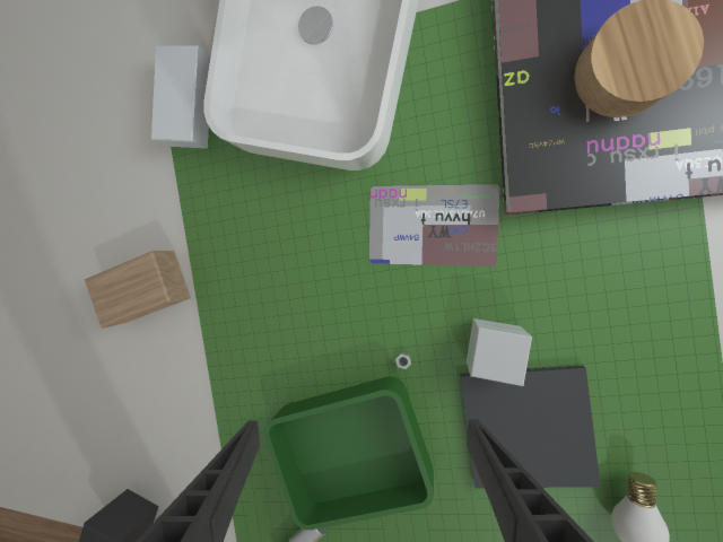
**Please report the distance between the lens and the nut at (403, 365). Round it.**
about 25 centimetres

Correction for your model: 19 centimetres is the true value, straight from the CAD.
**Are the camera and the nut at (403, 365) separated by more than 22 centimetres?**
no

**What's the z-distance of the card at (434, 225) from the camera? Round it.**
about 18 centimetres

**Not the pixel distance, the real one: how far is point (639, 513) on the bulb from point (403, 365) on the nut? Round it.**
about 12 centimetres

